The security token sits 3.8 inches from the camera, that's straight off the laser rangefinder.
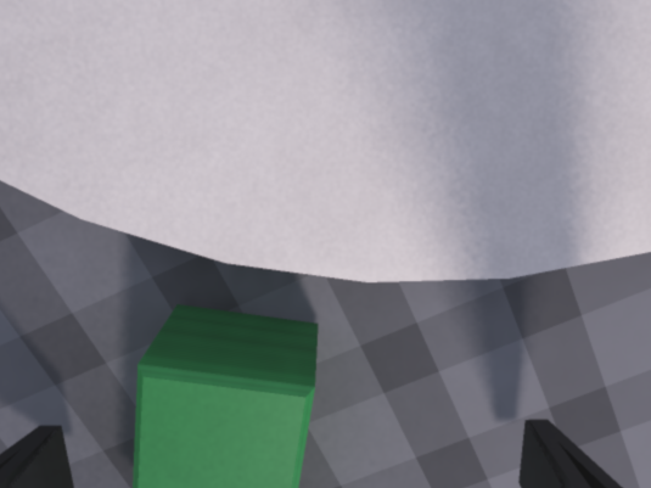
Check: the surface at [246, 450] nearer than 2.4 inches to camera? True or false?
false
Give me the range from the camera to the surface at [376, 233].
roughly 3.3 inches
